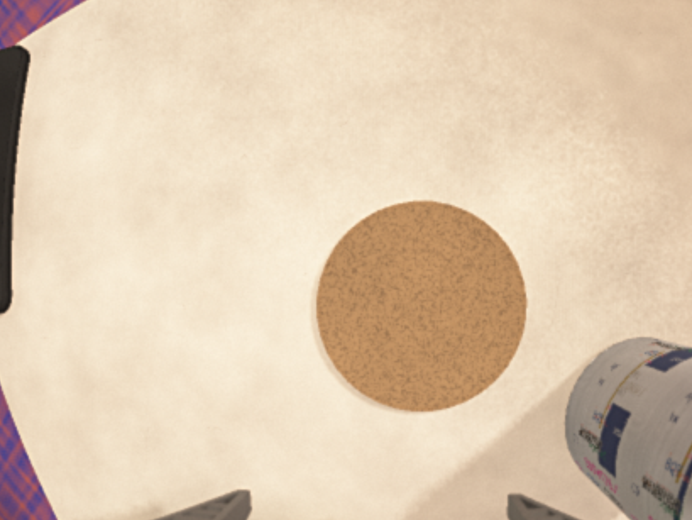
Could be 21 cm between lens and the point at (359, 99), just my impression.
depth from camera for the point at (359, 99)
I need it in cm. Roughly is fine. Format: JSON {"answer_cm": 22}
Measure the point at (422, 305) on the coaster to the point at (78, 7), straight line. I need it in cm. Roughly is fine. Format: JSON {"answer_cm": 24}
